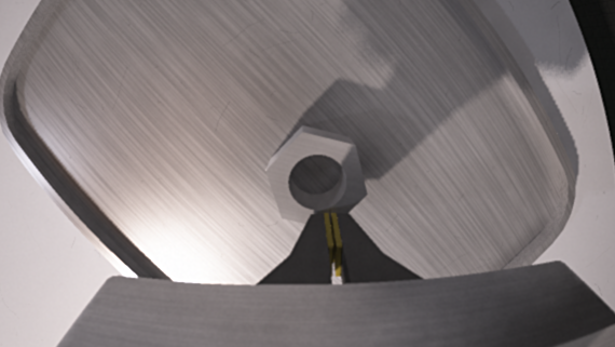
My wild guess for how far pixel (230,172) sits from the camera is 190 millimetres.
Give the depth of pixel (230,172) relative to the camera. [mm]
160 millimetres
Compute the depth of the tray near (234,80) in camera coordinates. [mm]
148 millimetres
